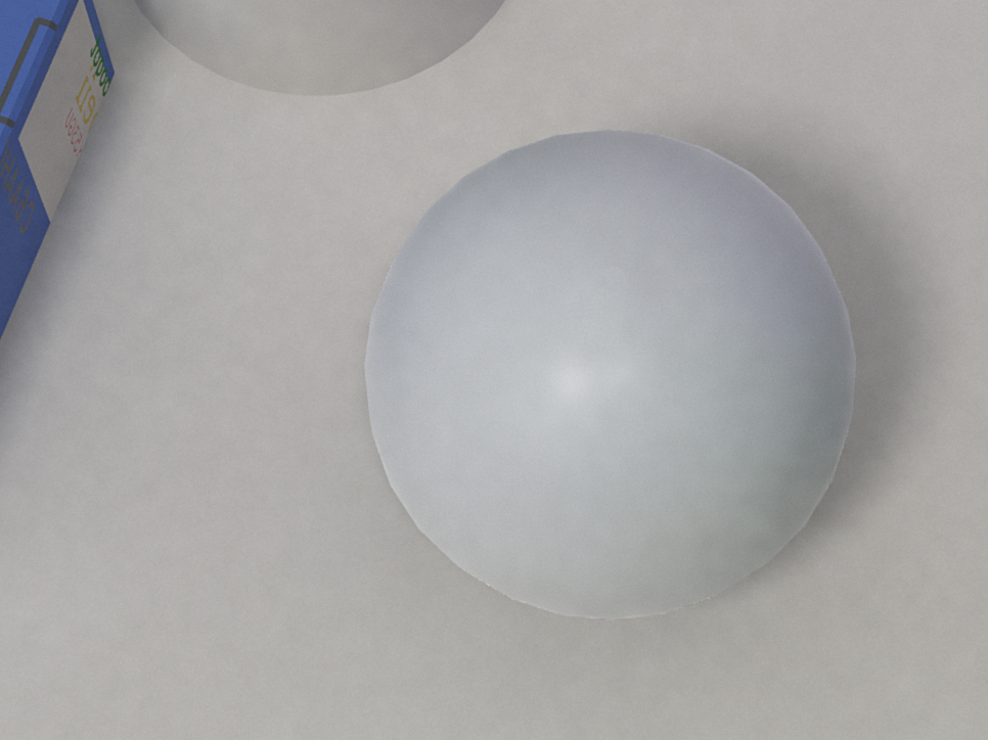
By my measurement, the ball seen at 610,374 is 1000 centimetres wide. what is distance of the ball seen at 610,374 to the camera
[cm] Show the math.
1000 centimetres can't be right, so I'll go by the picture.
Actual span: about 5.8 cm
Endpoints: (368, 401), (853, 347)
Span in pixels = sqrt((853 - 368)^2 + (401 - 347)^2) = 488 px
Focal length: about 3170 px
Distance from the camera = focal length * actual span / span in pixels = 3170 * 5.8 / 488 = 37.7 cm
